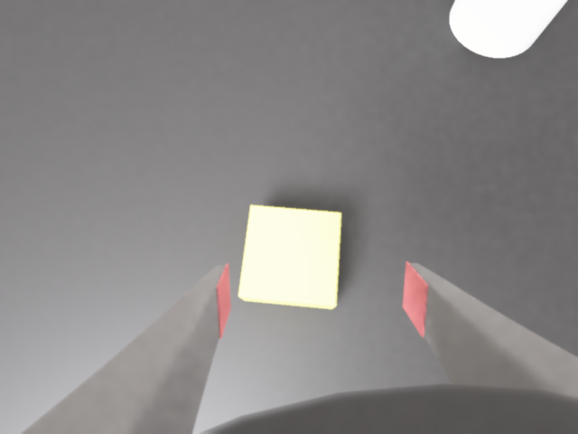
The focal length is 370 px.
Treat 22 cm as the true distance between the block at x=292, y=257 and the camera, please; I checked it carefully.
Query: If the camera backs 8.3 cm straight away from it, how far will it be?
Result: 30.3 cm
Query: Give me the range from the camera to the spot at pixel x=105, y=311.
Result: 24.1 cm
